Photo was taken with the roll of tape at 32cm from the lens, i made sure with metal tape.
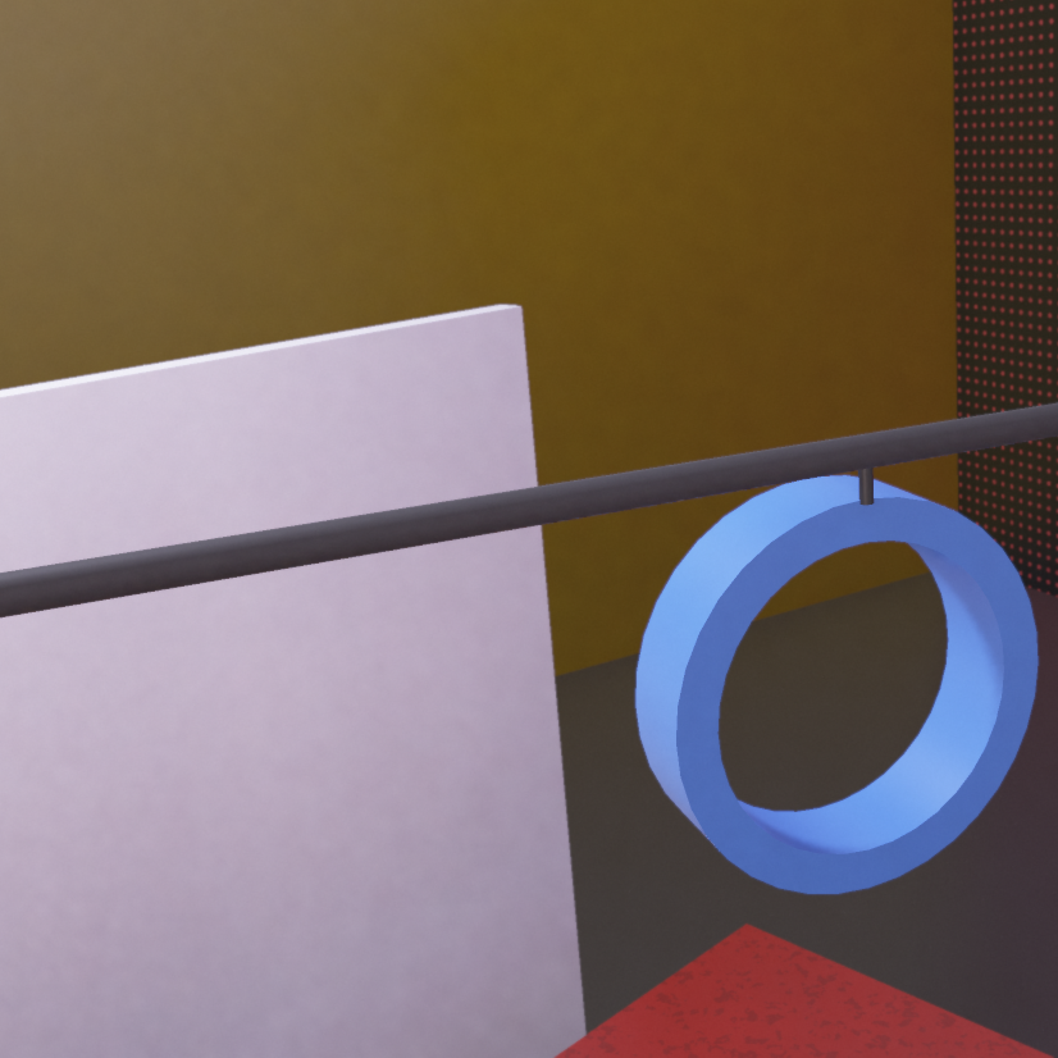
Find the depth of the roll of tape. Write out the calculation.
Depth ≈ 32.0 cm (your figure)
No estimate is needed, so the answer is 32.0 cm.
